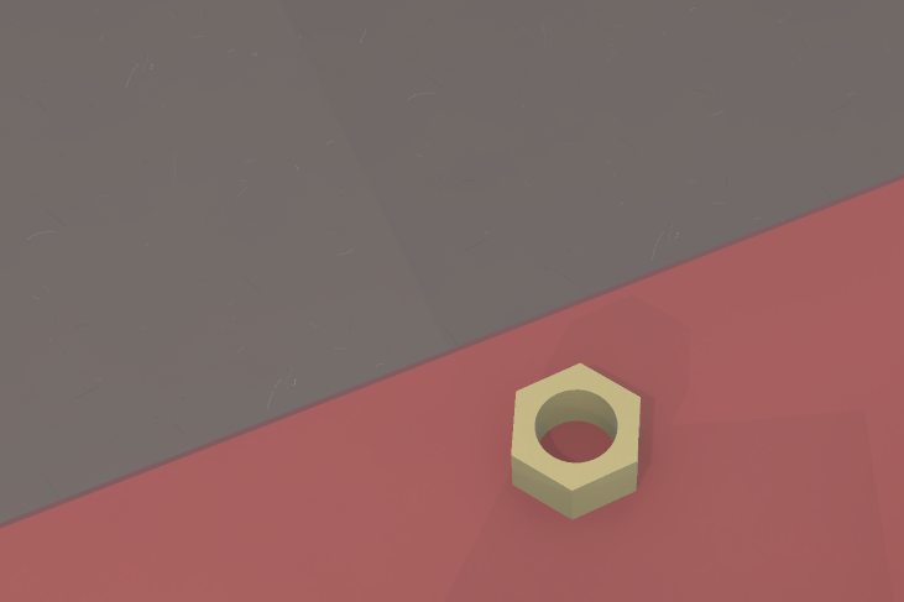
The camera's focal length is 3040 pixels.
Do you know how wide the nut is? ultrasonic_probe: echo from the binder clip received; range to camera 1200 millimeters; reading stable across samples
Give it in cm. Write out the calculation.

Distance ≈ 46.4 cm
Opposite edges: (512, 437), (639, 444)
Apparent size = √((639 - 512)² + (444 - 437)²) = 127 px
Physical size = distance × apparent size / focal length = 46.4 × 127 / 3040 = 1.9 cm
